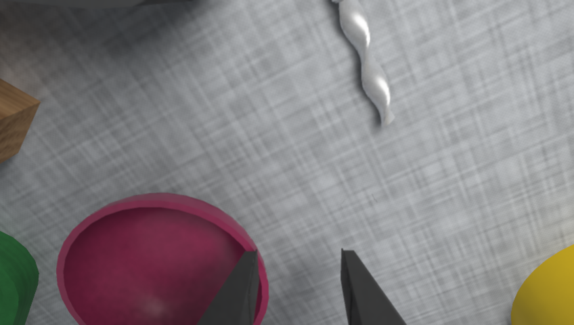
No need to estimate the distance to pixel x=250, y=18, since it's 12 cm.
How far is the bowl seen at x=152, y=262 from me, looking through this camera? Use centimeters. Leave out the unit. 15.5
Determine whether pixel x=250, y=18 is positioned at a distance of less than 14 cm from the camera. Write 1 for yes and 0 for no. 1
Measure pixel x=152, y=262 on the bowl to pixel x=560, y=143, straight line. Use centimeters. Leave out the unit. 16.2
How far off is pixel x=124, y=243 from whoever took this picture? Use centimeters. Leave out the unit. 15
